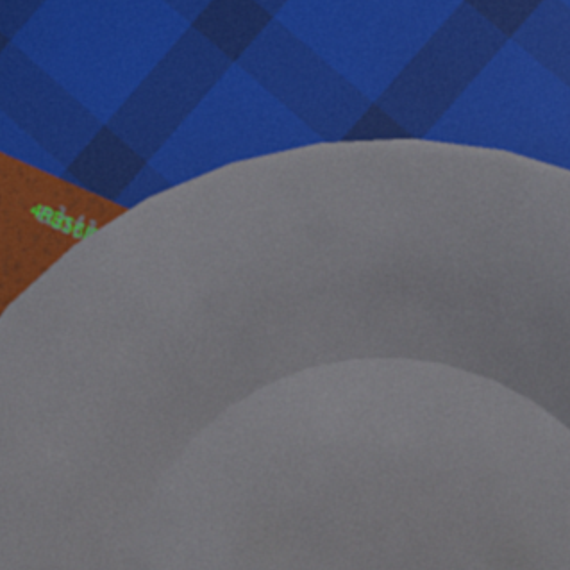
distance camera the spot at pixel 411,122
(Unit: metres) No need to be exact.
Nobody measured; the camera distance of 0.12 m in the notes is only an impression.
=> 0.17 m
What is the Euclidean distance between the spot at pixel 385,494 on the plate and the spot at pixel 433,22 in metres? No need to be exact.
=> 0.13 m
